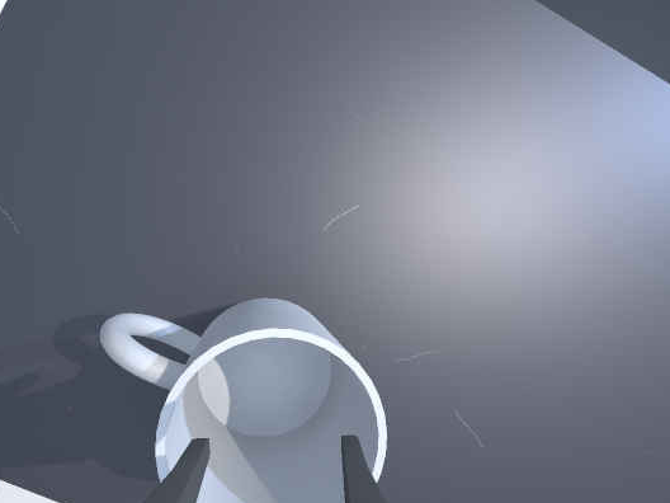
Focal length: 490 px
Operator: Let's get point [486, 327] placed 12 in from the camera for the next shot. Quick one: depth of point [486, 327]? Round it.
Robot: Approx. 11 in.
